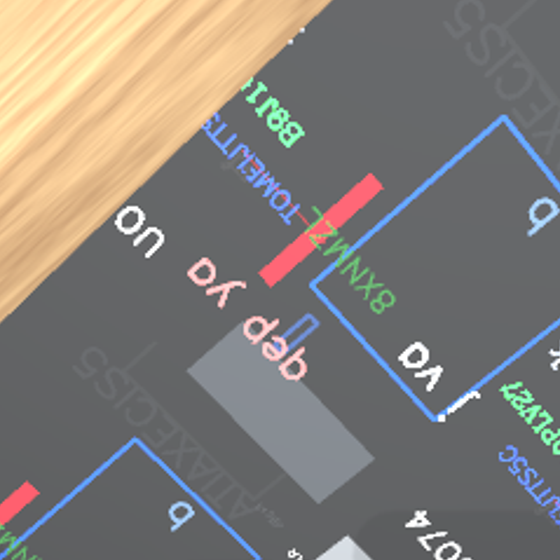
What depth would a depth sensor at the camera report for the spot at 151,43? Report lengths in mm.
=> 142 mm.
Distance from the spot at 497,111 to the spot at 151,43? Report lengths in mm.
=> 59 mm.
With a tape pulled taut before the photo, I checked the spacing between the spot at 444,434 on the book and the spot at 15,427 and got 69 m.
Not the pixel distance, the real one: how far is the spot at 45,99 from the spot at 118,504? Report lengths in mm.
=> 69 mm.
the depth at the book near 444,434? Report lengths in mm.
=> 130 mm.
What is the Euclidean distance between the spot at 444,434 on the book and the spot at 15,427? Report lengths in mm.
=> Roughly 69 mm. The 69 m figure must have the wrong number or unit.
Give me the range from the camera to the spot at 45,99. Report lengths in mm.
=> 145 mm.
